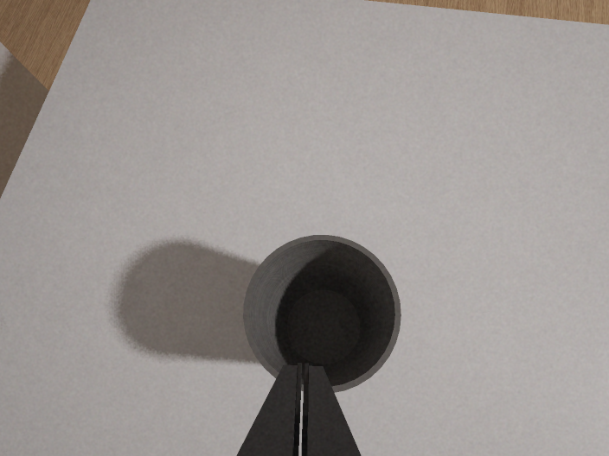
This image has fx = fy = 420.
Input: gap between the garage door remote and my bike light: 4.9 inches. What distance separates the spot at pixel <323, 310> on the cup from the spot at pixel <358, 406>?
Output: A string stretched from the spot at pixel <323, 310> on the cup to the spot at pixel <358, 406> would measure 2.6 inches.
